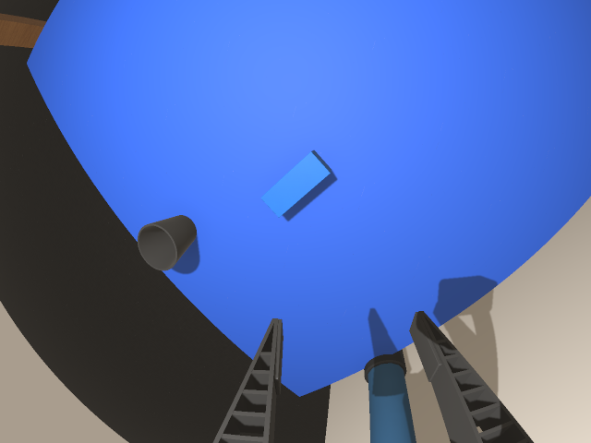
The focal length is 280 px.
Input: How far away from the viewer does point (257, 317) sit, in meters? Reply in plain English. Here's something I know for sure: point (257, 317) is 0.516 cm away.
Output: 0.516 cm can't be right. It looks like about 0.516 metres.
